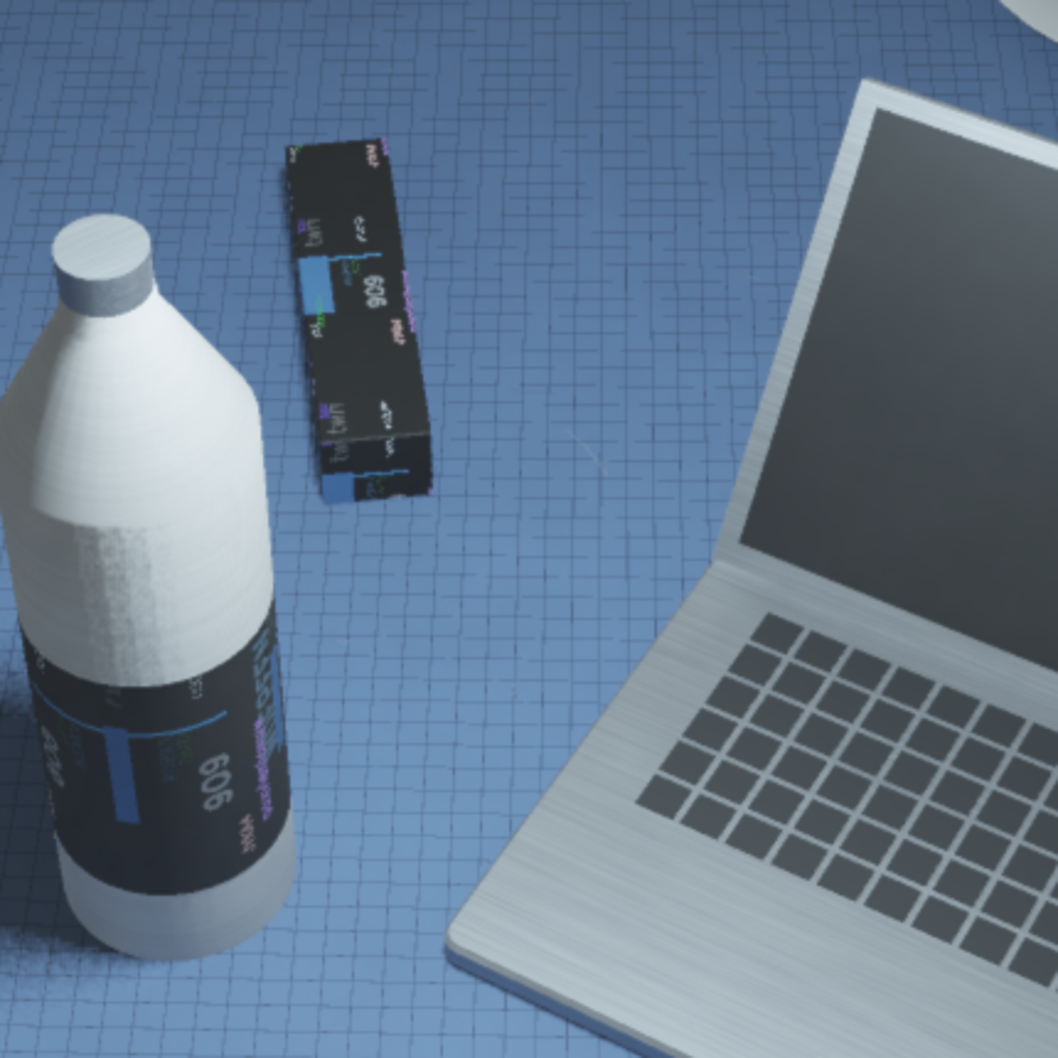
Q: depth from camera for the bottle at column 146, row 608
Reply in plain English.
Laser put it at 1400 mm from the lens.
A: It's 1400 mm away.
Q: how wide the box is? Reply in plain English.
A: 64 mm wide.
